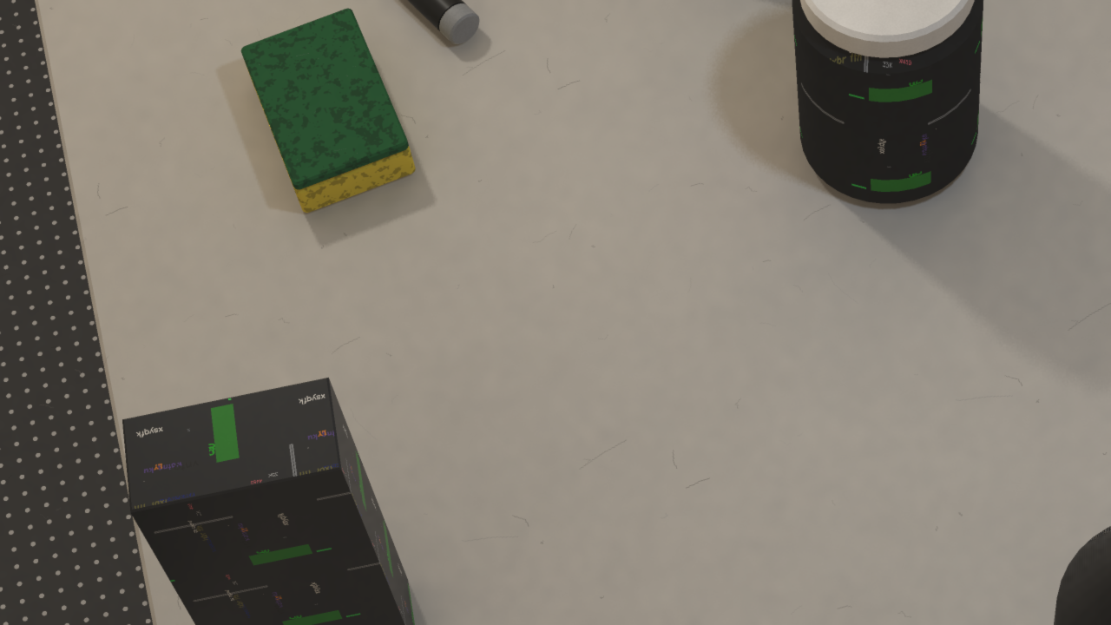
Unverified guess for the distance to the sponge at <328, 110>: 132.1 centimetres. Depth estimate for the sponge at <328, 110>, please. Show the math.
Physical size ≈ 5.7 cm
Edges: (271, 131), (384, 87)
Size in pixels = √((384 − 271)² + (131 − 87)²) = 121 px
Focal length ≈ 2590 px
Depth = focal length × physical size / size in pixels = 2590 × 5.7 / 121 = 122.0 cm
